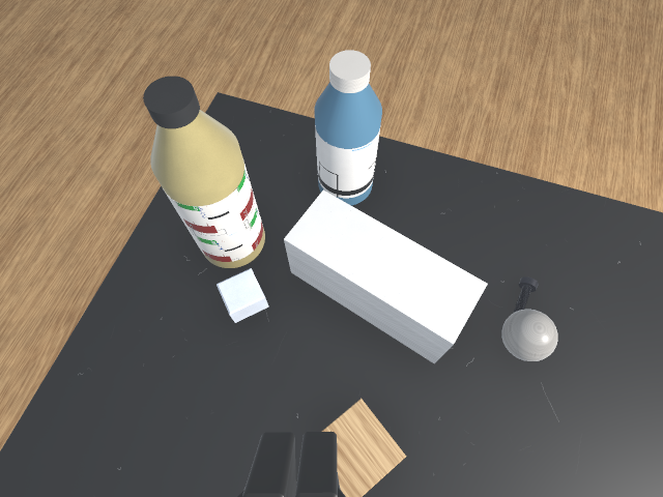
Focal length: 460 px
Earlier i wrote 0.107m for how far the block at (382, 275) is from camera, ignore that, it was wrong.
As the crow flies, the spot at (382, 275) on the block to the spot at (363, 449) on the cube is 0.125m.
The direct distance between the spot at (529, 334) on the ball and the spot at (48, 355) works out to 1.069m.
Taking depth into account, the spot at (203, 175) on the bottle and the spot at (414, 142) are 1.075m apart.
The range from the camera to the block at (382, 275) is 0.35m.
